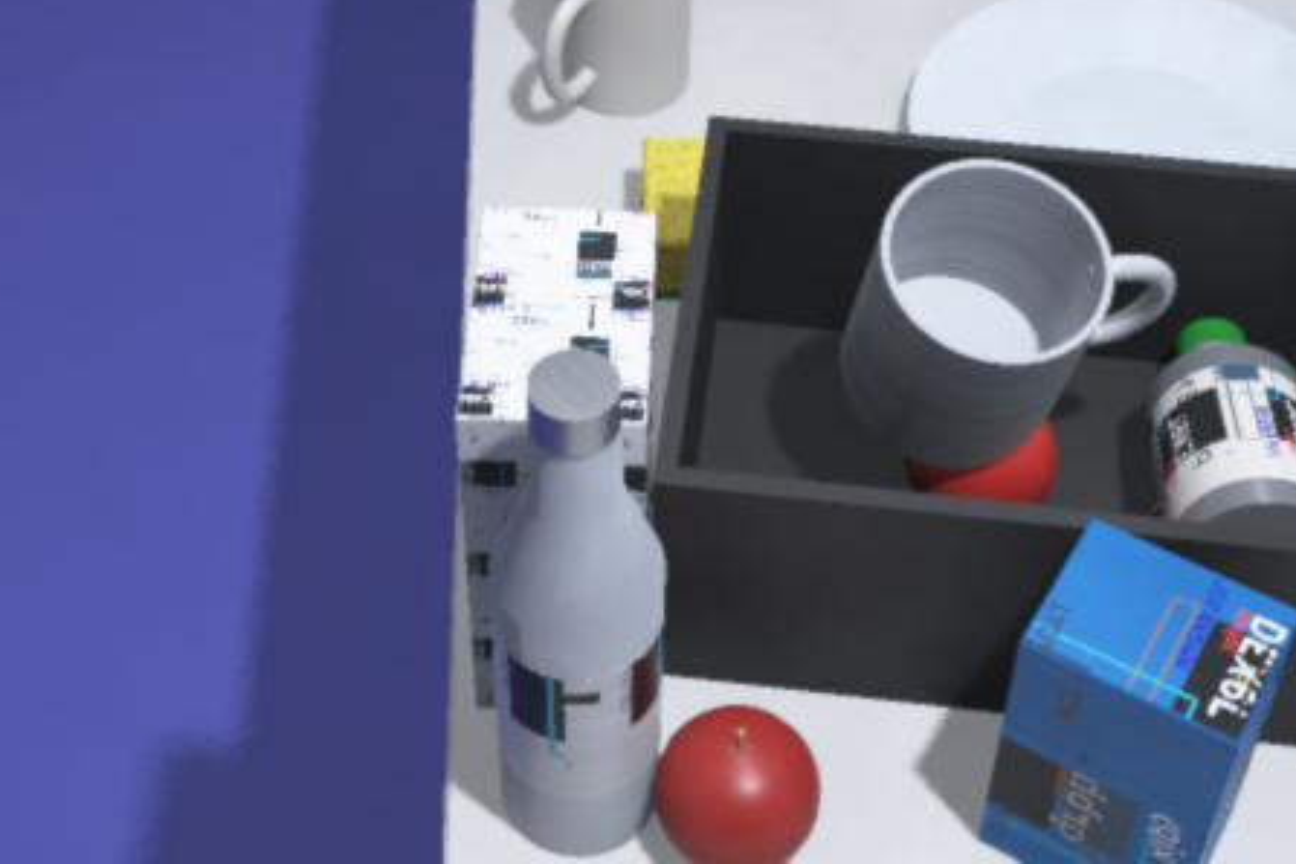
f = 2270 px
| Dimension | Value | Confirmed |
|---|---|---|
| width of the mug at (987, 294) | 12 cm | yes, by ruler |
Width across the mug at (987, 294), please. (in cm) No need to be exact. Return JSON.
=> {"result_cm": 12}
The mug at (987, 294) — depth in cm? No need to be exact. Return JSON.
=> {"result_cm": 95}
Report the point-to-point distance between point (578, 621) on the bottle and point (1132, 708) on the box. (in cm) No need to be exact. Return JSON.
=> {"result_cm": 19}
